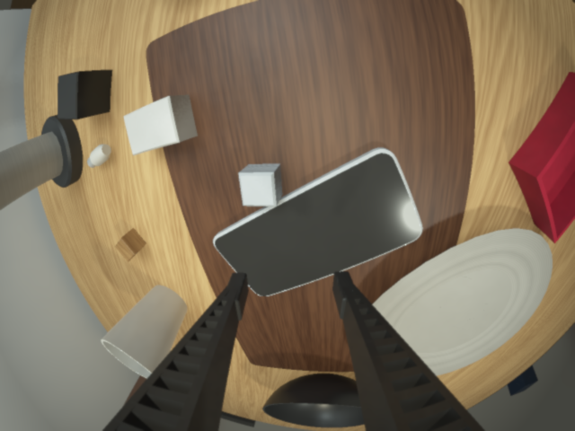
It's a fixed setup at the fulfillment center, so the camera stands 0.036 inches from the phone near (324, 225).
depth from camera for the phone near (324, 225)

That 0.036 inches doesn't fit this picture. I'd estimate 6.3 inches.

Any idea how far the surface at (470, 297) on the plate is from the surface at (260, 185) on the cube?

9 inches

